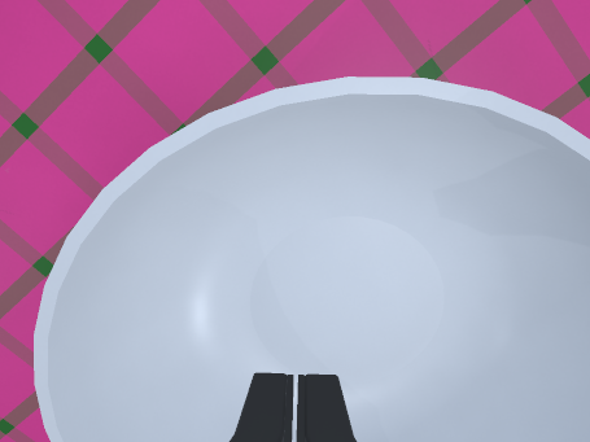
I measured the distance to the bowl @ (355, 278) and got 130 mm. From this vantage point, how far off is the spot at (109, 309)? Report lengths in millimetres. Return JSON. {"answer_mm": 109}
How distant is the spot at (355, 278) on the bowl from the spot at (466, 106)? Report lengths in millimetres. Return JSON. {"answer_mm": 60}
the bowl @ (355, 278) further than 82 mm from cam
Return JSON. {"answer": true}
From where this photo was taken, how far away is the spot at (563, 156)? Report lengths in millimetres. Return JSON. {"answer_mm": 85}
